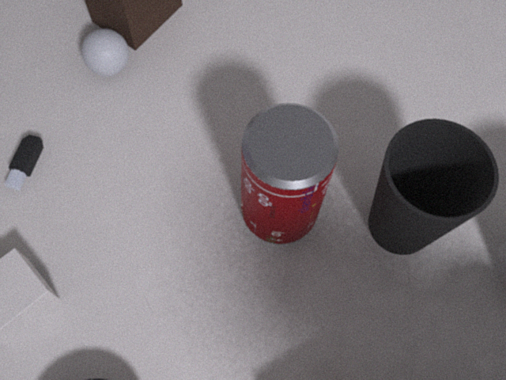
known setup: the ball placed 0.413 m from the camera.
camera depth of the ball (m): 0.413
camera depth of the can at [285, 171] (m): 0.303
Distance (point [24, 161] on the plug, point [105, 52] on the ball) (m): 0.096
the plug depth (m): 0.4
